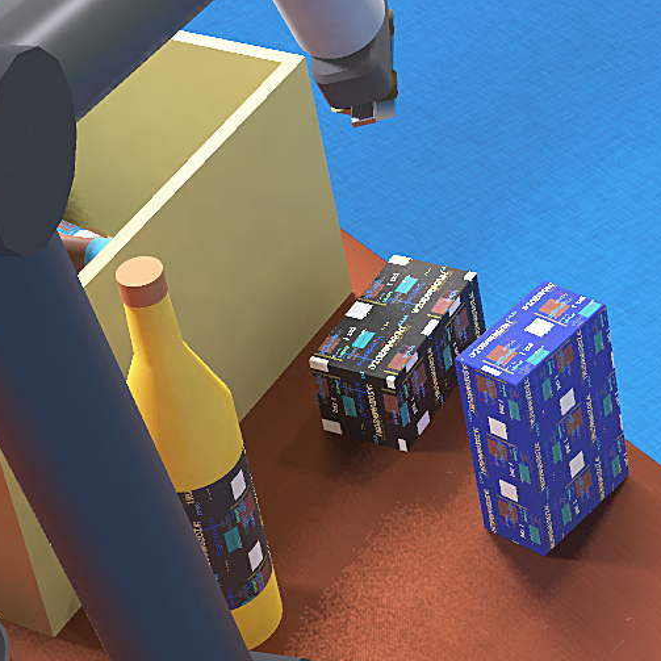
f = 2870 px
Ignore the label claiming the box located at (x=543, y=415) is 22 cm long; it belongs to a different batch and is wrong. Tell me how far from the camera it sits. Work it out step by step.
Actual size: about 17.0 cm
Endpoints: (525, 297), (560, 541)
Size in pixels = sqrt((560 - 525)^2 + (541 - 297)^2) = 246 px
Distance from the camera = focal length * actual size / size in pixels = 2870 * 17.0 / 246 = 198.3 cm
